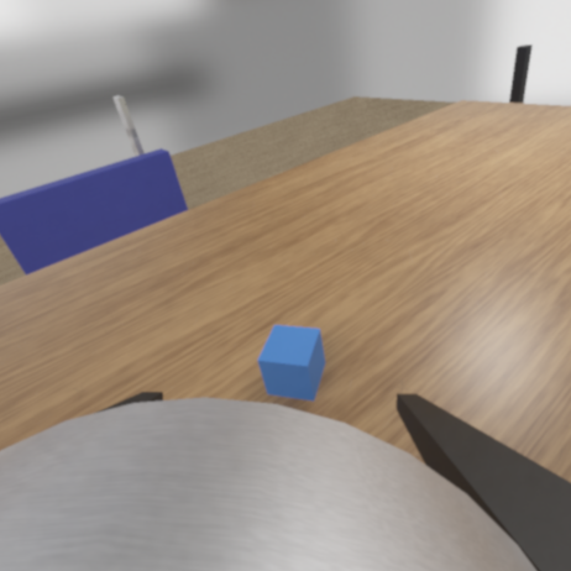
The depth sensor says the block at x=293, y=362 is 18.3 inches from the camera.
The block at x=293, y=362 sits 18.3 inches from the camera.
